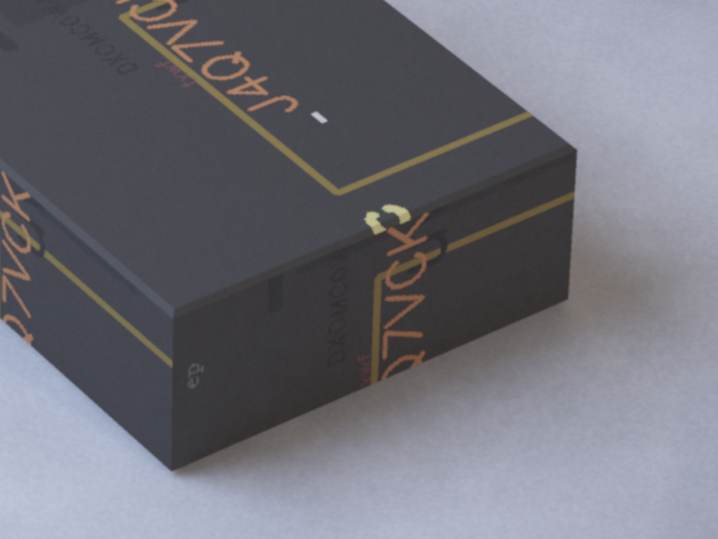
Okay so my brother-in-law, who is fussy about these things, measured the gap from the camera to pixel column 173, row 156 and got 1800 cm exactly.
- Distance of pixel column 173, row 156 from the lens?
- Roughly 78.6 cm. The 1800 cm figure must have the wrong number or unit.
